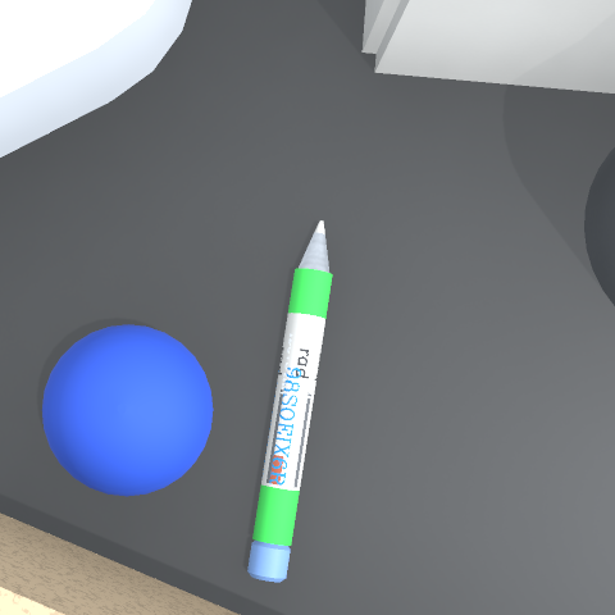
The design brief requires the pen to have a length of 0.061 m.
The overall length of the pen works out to 0.085 m.
